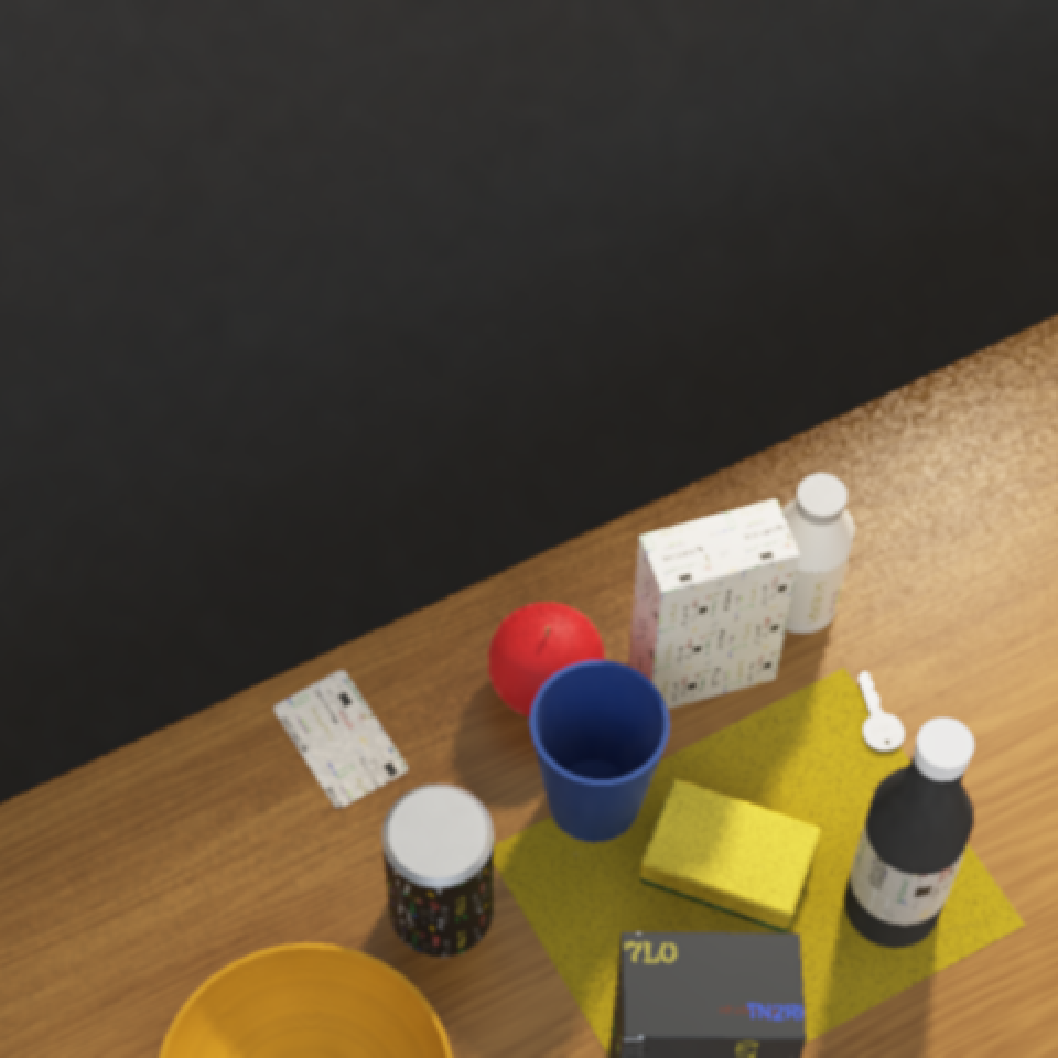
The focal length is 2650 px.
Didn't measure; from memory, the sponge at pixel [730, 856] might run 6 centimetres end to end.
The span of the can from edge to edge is 6 centimetres.
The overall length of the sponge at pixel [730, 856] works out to 10 centimetres.
